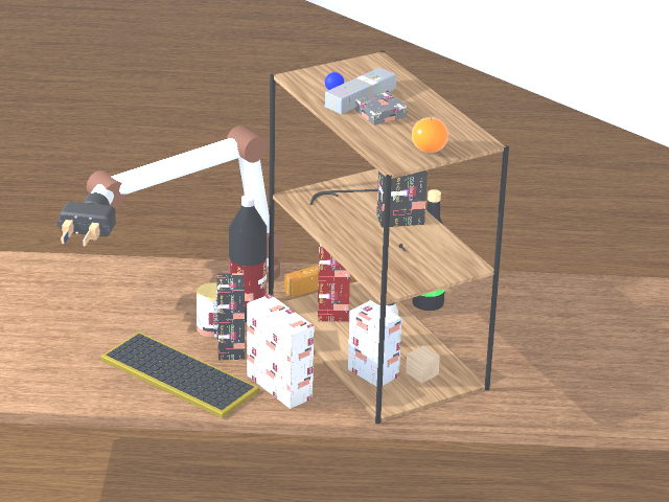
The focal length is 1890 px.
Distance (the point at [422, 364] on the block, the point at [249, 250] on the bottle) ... 1.6 ft
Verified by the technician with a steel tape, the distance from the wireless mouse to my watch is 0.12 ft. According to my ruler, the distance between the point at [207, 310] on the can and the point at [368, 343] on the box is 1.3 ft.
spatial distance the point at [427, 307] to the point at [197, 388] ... 2 ft
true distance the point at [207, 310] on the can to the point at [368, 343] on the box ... 1.3 ft
